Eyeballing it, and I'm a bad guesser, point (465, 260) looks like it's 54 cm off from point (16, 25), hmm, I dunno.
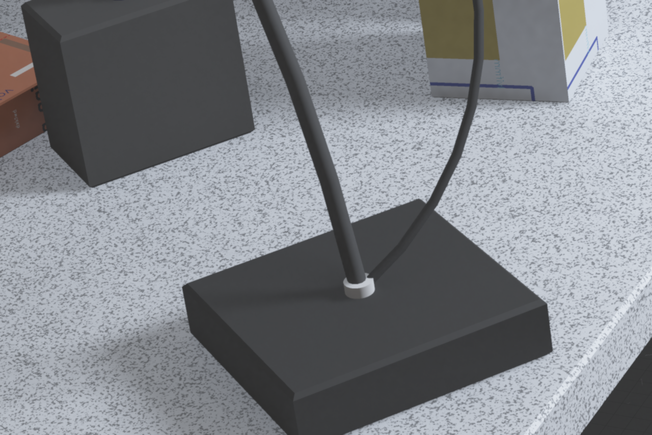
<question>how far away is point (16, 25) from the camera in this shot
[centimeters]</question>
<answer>152.4</answer>
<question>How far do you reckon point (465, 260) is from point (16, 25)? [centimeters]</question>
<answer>41.1</answer>
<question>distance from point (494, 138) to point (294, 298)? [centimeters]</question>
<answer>19</answer>
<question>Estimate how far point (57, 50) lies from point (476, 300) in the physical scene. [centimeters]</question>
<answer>26.3</answer>
